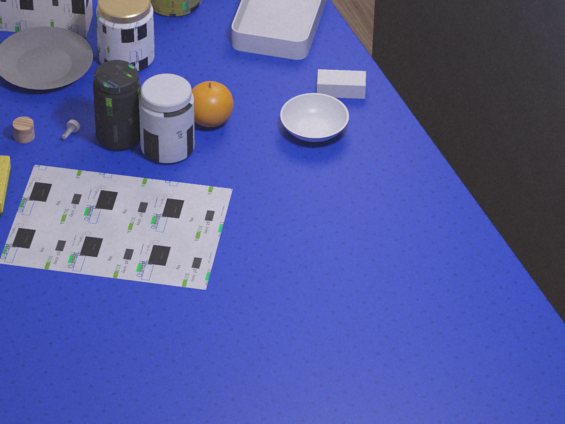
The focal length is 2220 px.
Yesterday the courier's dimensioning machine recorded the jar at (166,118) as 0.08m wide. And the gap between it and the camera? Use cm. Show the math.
Physical size ≈ 8.0 cm (your figure)
Edges: (139, 119), (193, 117)
Size in the image = √((193 − 139)² + (119 − 117)²) = 54 px
Distance from the camera = focal length × physical size / size in the image = 2220 × 8.0 / 54 = 328.9 cm
